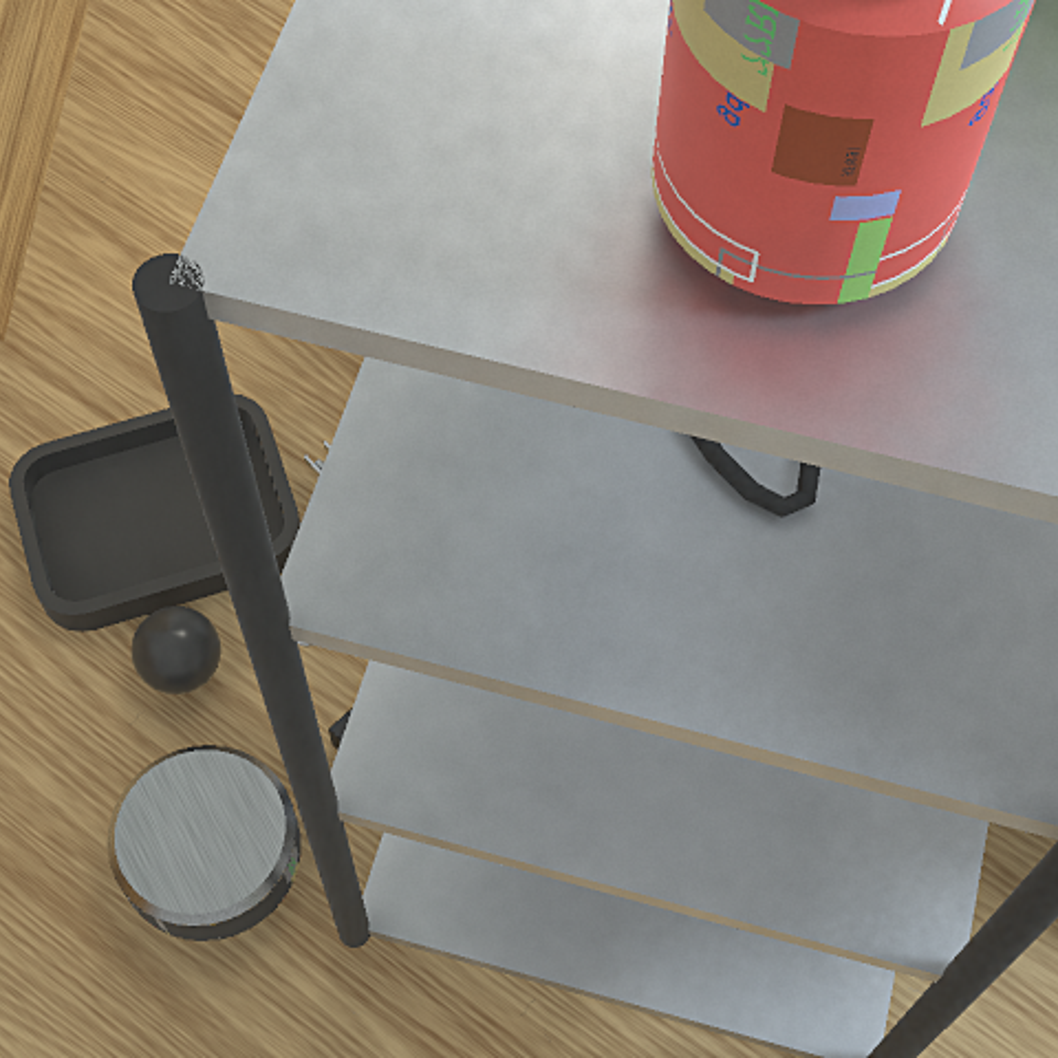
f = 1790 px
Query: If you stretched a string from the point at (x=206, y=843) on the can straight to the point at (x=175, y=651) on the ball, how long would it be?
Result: 9.4 cm.
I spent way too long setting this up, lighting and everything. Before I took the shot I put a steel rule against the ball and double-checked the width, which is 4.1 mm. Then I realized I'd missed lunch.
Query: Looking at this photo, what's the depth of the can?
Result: 80.6 cm.
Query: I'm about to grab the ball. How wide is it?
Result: 4.1 mm can't be right. It looks like about 4.1 cm.
